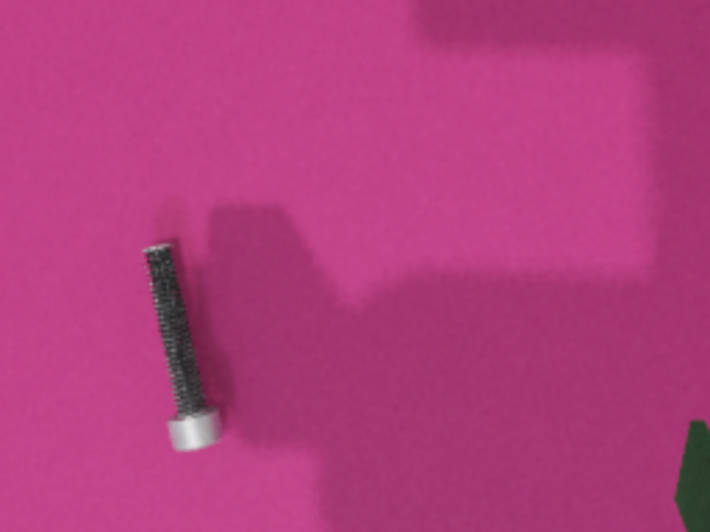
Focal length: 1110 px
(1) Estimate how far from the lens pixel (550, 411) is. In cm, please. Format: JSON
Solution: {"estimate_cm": 19.9}
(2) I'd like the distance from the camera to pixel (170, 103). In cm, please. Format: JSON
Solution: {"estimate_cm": 20}
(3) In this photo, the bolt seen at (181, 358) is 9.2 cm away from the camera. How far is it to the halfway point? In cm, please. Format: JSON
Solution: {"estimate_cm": 4.6}
